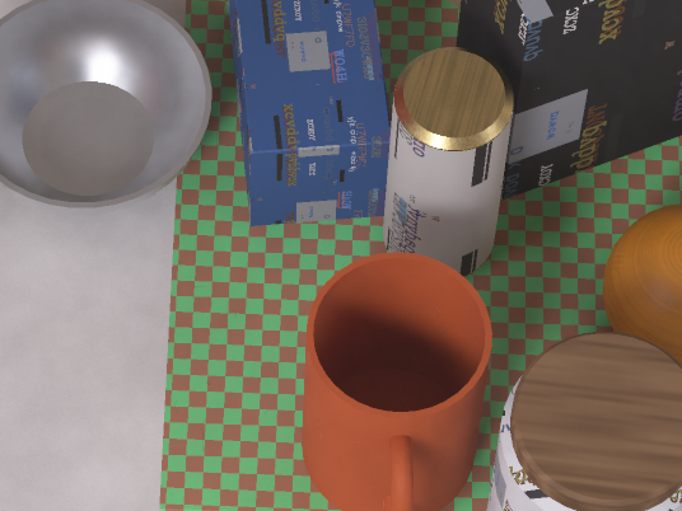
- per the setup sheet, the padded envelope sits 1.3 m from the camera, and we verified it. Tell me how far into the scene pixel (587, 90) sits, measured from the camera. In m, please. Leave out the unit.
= 1.56
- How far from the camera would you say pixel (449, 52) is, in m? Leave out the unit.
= 1.51
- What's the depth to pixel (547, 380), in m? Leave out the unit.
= 1.45
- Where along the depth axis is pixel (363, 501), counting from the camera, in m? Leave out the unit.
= 1.53
